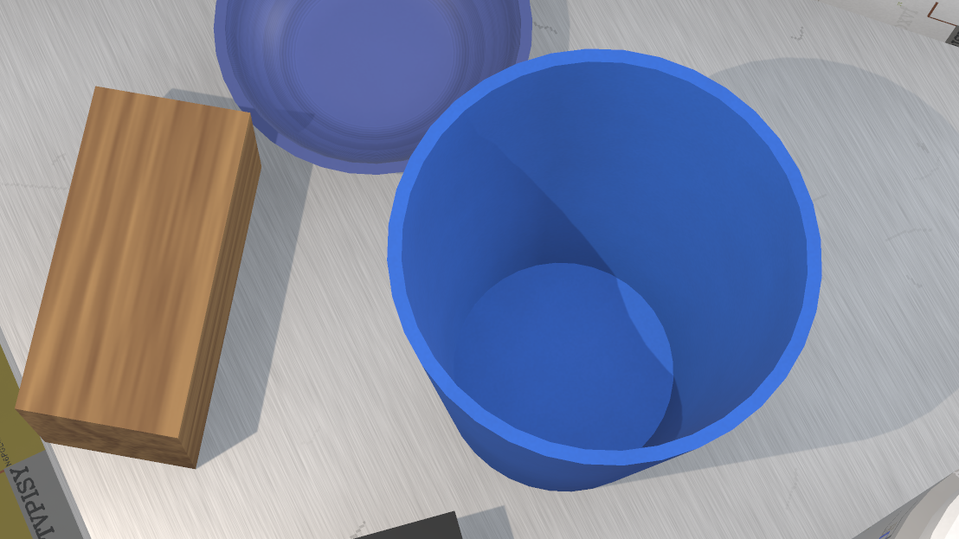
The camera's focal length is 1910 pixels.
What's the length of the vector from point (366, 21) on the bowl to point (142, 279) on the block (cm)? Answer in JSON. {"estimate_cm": 10.6}
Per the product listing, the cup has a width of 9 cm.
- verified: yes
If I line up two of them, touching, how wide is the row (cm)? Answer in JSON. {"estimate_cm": 18}
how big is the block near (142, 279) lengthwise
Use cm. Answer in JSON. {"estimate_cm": 9.1}
